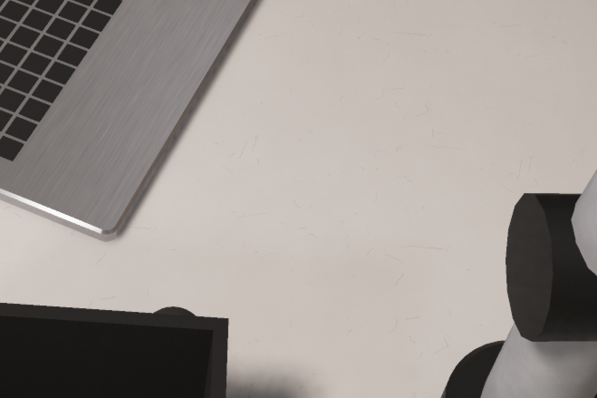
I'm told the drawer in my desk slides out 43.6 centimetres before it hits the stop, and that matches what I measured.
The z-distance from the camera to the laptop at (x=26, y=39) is 96.7 centimetres.
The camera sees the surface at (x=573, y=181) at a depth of 96.8 centimetres.
